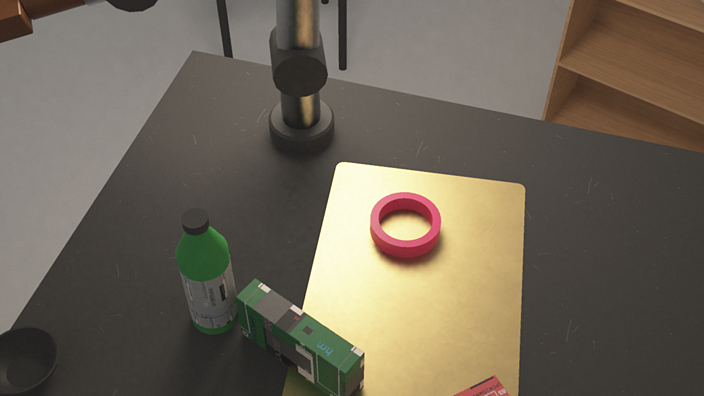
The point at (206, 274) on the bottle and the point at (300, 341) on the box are 13.4 centimetres apart.
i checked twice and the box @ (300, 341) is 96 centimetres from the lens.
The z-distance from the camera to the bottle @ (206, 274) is 96.3 centimetres.
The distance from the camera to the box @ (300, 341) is 96 centimetres.
